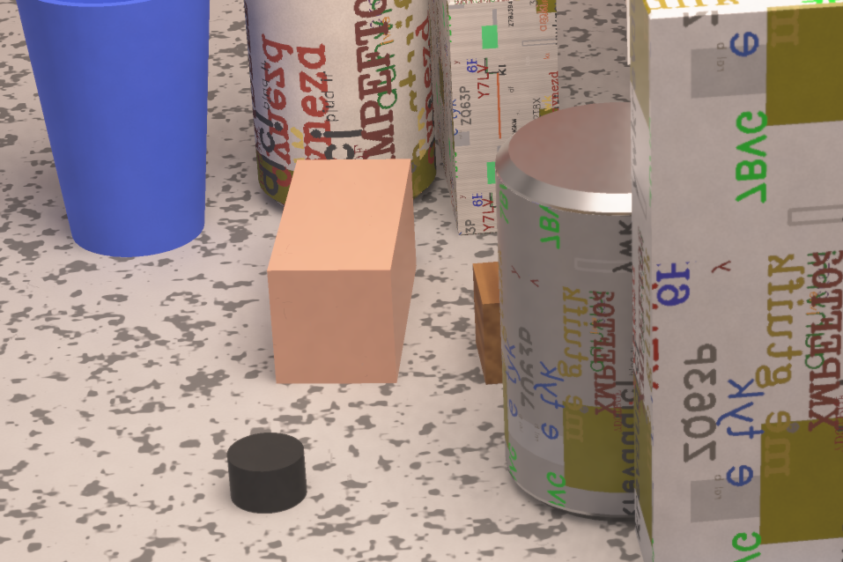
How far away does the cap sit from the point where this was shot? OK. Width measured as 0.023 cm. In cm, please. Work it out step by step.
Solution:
0.023 cm can't be right, so I'll go by the picture.
Real size ≈ 2.3 cm
Opposite edges: (229, 475), (304, 470)
Apparent size = √((304 - 229)² + (475 - 470)²) = 75 px
Focal length ≈ 2760 px
Distance = focal length × real size / apparent size = 2760 × 2.3 / 75 = 84.6 cm
